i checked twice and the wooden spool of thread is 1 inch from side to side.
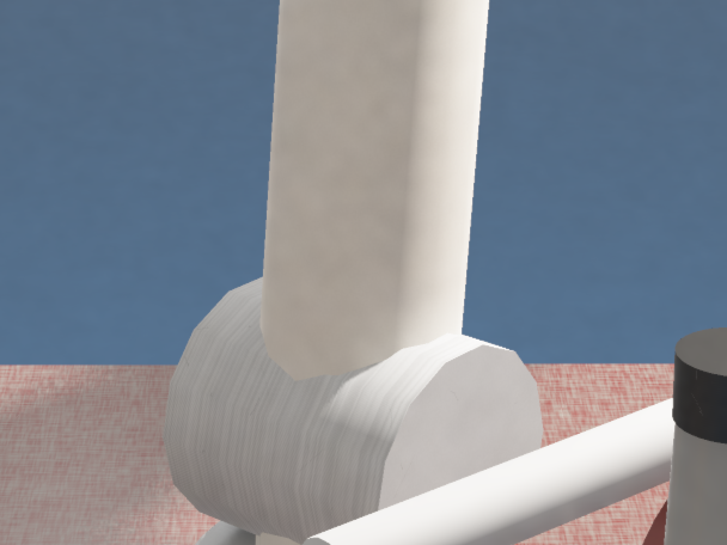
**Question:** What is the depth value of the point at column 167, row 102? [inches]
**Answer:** 156 inches

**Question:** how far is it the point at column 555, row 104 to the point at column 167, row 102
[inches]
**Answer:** 22 inches

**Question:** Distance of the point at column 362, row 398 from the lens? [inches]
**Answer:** 41 inches

